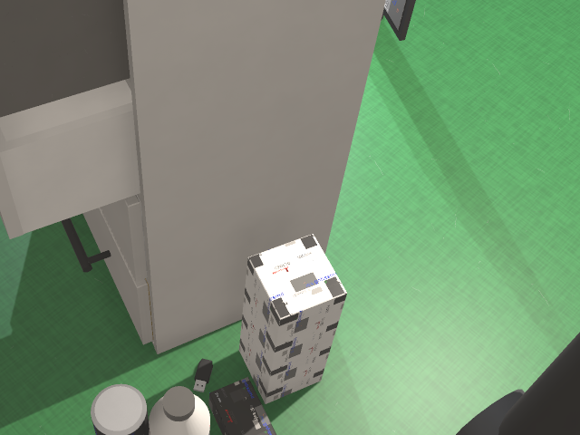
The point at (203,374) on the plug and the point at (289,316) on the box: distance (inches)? 8.5 in
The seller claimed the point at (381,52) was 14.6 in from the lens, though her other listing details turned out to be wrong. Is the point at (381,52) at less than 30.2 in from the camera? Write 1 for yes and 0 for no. 0
